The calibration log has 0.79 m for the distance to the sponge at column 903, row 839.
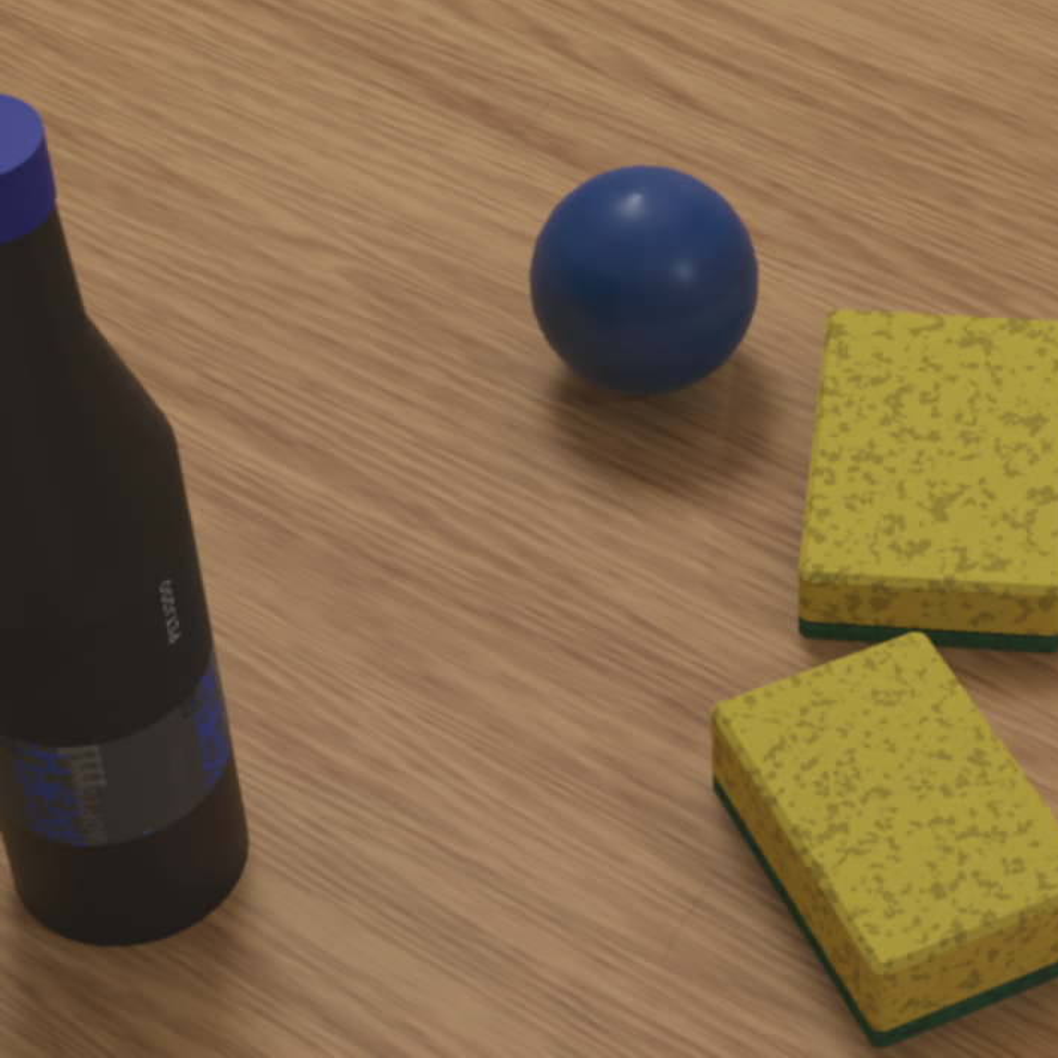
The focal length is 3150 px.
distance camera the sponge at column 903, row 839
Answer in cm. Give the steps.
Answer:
Distance from the camera: about 79.0 cm (given)
Answer: 79.0 cm
